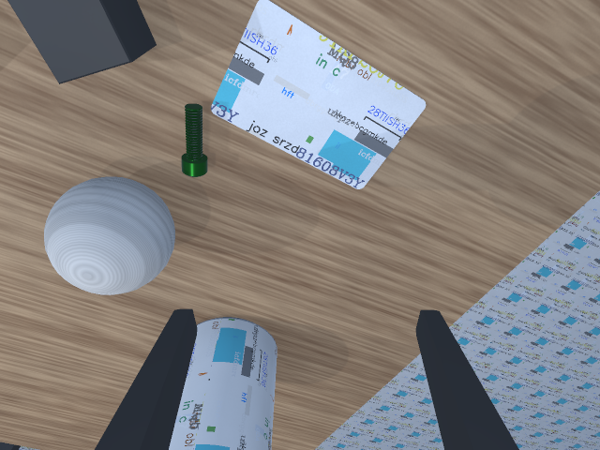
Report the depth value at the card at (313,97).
approximately 18cm
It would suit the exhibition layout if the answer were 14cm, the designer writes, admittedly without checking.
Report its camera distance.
approximately 18cm
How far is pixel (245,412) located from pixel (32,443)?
approximately 30cm
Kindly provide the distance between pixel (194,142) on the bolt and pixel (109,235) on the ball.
approximately 6cm
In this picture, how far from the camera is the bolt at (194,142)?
approximately 18cm
